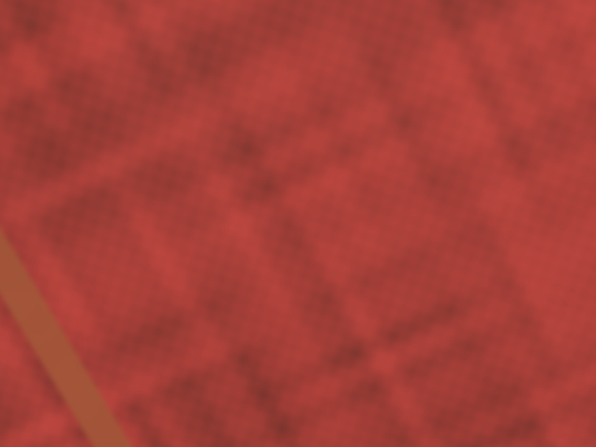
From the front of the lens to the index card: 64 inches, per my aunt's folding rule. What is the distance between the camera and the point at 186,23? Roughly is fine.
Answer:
5 inches
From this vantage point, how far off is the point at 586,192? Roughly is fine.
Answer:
5 inches
